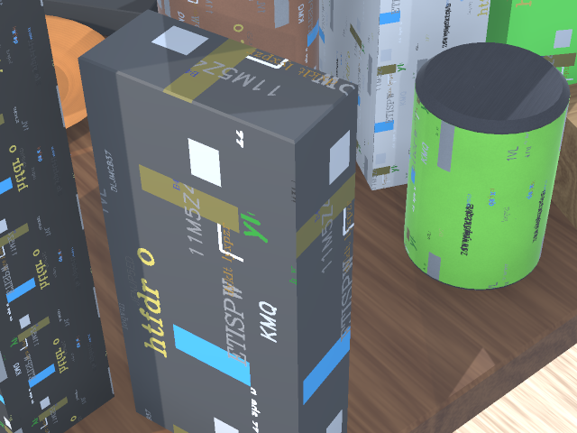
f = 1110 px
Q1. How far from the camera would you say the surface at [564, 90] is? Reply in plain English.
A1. Somewhere near 52.9 centimetres.

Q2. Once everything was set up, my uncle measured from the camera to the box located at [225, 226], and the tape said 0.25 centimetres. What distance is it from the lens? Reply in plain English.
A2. About 40.1 centimetres, going by the photo. Is 0.25 centimetres a typo?

